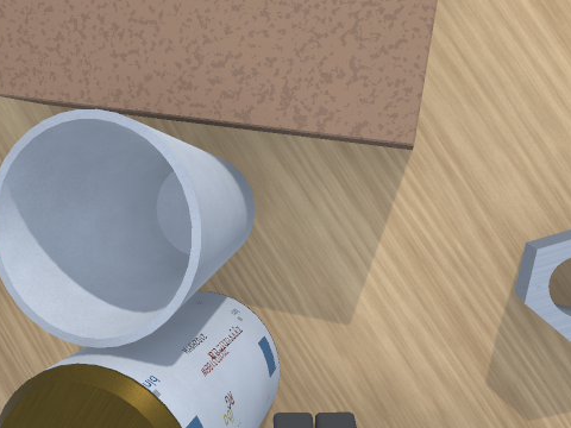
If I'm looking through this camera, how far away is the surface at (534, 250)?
213mm
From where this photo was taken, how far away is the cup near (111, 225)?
228mm
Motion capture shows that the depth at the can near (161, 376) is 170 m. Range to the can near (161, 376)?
That 170 m doesn't fit this picture. I'd estimate 166mm.
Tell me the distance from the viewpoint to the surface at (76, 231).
207mm
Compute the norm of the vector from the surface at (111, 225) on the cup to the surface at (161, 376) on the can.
86mm
